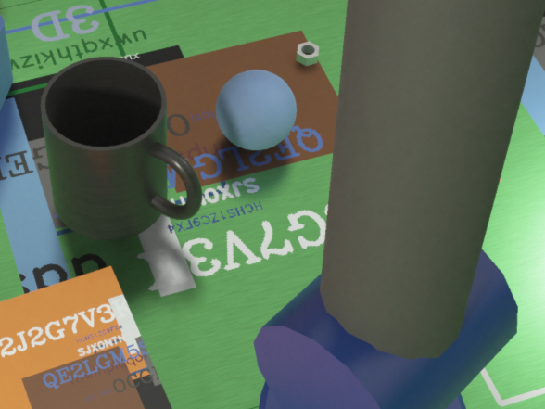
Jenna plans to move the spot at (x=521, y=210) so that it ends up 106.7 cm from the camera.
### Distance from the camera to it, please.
82.7 cm

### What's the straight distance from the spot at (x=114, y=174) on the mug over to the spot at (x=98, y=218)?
4.8 cm

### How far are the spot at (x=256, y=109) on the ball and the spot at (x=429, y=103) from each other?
37.8 cm

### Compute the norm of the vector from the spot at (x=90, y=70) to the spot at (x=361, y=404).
31.4 cm

